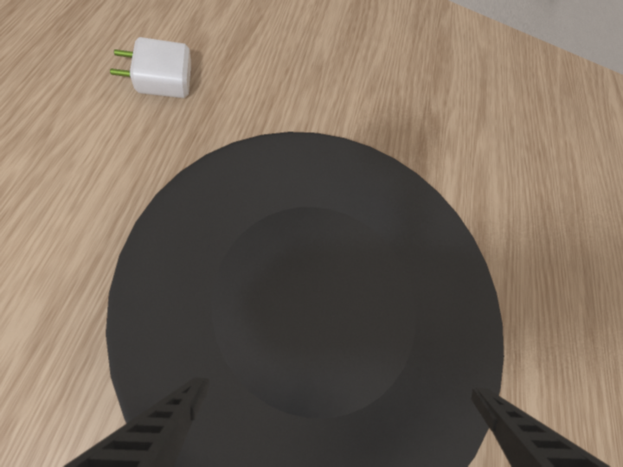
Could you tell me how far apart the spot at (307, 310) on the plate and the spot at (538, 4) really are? 2576 millimetres
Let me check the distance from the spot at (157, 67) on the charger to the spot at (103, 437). 230 millimetres
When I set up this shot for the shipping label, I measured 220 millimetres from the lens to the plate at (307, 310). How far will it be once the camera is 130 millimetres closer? 90 millimetres
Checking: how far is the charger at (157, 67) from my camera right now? 245 millimetres
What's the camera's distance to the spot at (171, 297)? 196 millimetres
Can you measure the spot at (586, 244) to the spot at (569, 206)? 38 millimetres
